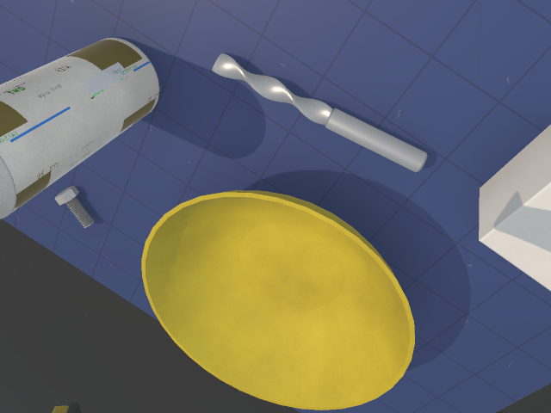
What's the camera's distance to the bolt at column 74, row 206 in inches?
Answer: 15.6
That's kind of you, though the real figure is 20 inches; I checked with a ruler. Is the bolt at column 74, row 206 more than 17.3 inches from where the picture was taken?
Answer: yes
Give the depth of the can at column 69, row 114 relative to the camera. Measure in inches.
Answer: 12.5
